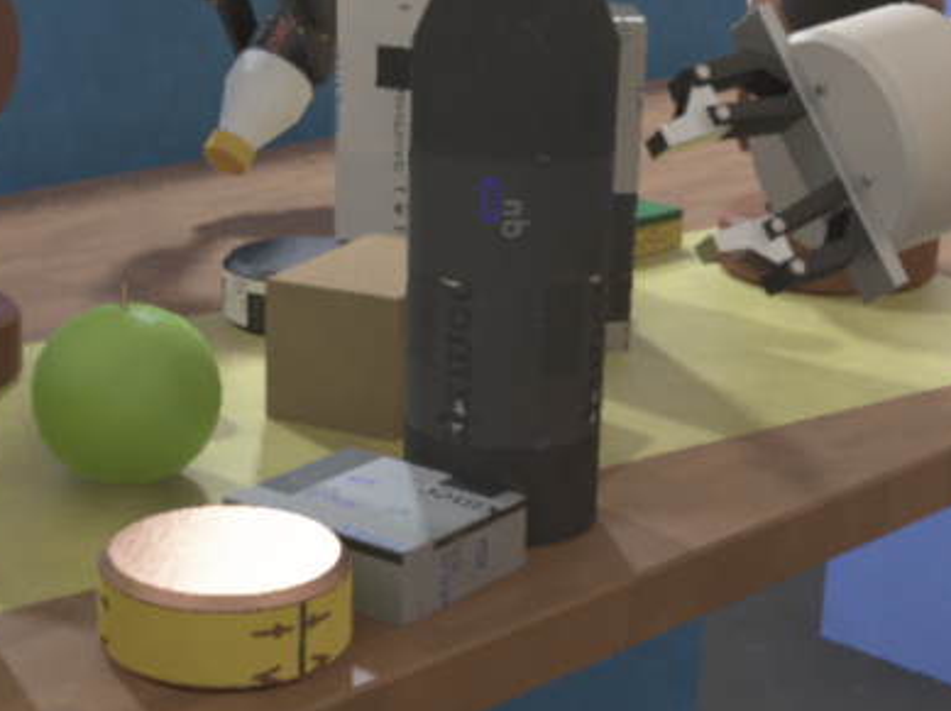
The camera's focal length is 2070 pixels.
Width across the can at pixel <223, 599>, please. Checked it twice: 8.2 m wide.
Roughly 8.2 centimetres. The 8.2 m figure must have the wrong number or unit.
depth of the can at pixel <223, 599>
Around 65.4 centimetres
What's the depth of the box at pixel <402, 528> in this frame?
Around 72.5 centimetres
